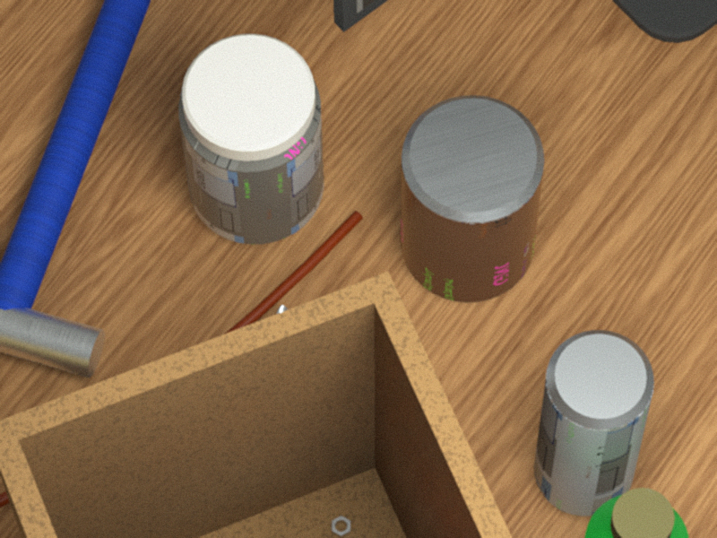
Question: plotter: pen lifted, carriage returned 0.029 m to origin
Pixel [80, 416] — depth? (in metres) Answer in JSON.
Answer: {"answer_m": 1.32}

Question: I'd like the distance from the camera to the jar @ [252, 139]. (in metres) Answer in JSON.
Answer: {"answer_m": 1.5}

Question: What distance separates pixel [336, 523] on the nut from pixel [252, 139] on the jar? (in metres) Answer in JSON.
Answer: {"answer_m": 0.21}

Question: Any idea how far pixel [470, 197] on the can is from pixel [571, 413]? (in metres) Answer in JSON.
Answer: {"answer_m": 0.14}

